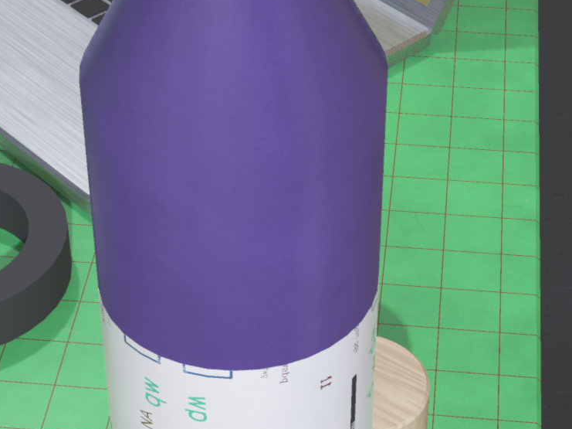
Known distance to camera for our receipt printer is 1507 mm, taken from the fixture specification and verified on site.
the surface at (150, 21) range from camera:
455 mm
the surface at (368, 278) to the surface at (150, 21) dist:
110 mm
